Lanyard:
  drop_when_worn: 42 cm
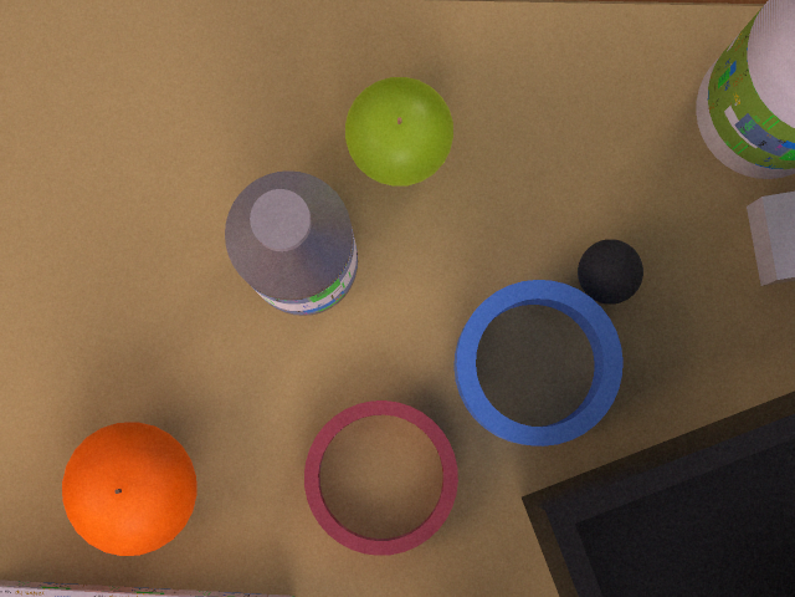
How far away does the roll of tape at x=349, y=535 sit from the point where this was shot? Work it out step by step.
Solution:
Physical size: about 9.2 cm
Endpoints: (304, 478), (457, 478)
Size in the image = 457 - 304 = 153 px
Focal length: about 1690 px
Depth = focal length * physical size / size in the image = 1690 * 9.2 / 153 = 101.6 cm
